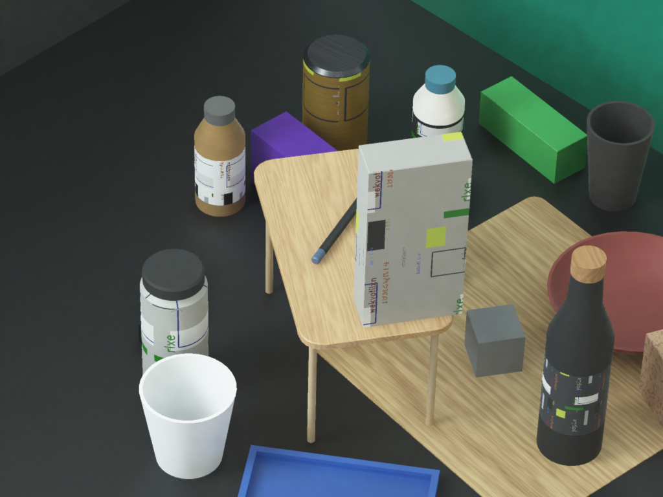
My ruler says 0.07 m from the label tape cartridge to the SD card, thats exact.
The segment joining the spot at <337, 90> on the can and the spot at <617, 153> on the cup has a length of 0.28 m.
